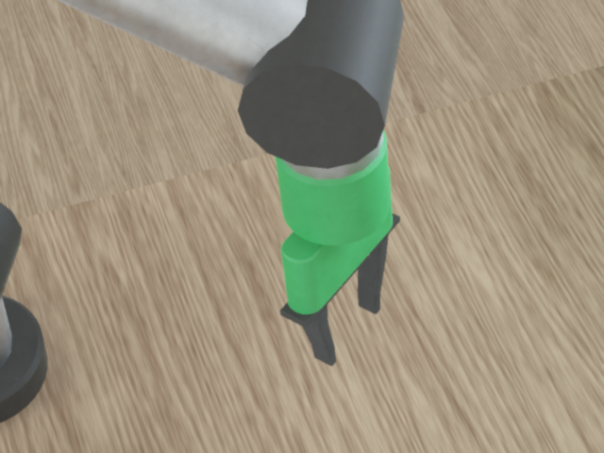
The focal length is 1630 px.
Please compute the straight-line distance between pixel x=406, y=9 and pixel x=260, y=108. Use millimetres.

1742 mm.

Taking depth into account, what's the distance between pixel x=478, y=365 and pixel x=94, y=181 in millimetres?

1220 mm.

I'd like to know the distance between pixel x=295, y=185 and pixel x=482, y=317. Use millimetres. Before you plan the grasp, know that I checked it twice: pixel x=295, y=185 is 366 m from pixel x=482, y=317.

About 366 mm, going by the photo. Is 366 m a typo?

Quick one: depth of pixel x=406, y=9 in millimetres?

2687 mm.

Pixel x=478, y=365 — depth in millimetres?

1335 mm.

